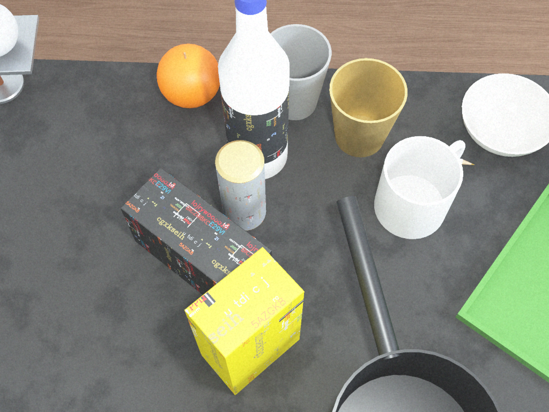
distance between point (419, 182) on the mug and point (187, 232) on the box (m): 0.311
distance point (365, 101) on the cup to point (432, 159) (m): 0.125
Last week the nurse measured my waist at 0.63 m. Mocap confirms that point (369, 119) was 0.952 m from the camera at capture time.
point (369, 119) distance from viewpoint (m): 0.952
